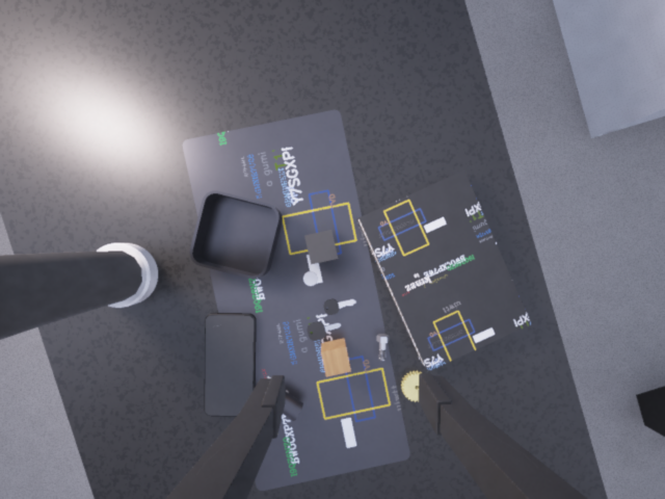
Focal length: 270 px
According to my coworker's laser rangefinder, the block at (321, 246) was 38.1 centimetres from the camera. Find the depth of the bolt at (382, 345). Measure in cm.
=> 39.3
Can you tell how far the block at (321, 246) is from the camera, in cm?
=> 38.1
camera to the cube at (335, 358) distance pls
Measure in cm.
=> 37
